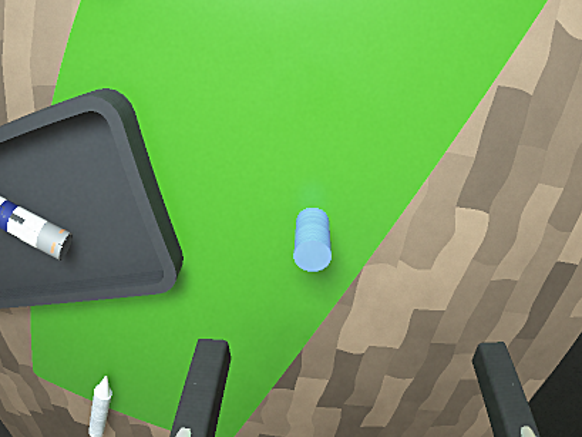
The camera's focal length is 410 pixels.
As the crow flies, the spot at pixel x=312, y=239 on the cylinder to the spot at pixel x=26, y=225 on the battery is 173 millimetres.
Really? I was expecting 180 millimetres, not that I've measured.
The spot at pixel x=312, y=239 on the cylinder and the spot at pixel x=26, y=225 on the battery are 173 millimetres apart.
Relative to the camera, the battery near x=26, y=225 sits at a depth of 214 millimetres.
